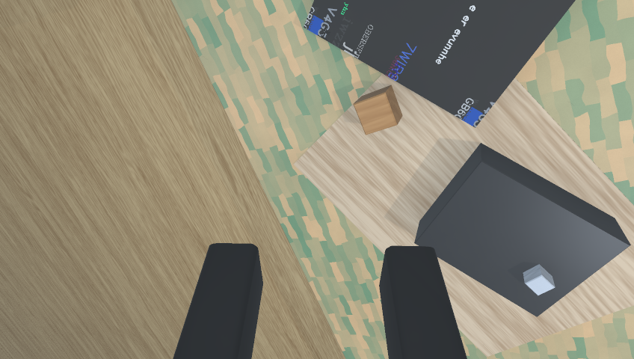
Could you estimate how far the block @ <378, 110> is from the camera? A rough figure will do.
35 centimeters
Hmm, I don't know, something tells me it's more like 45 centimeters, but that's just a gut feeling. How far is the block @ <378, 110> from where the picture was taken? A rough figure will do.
35 centimeters
